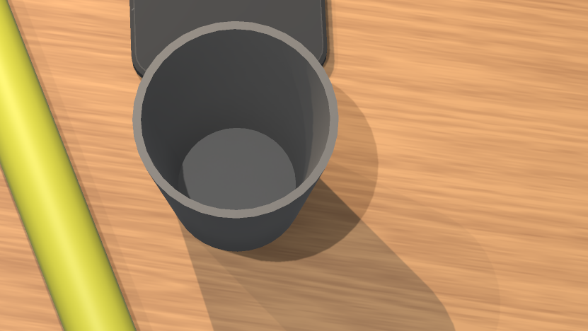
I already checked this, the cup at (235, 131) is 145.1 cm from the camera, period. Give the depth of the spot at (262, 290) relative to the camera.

around 143.4 cm

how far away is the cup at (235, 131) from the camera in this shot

145.1 cm

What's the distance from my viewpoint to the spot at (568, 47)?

around 147.1 cm

